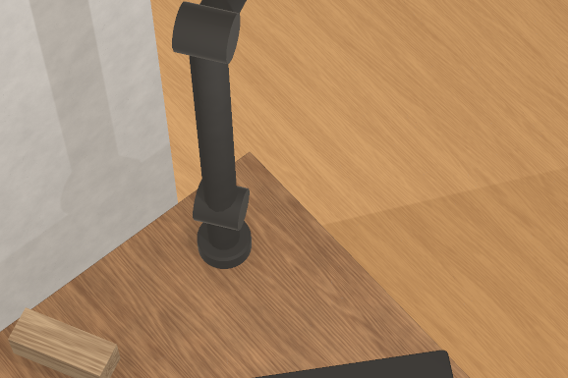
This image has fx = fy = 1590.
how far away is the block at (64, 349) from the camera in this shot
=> 2.4 meters
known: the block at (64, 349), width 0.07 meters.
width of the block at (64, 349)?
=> 0.07 meters
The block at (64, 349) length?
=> 0.17 meters
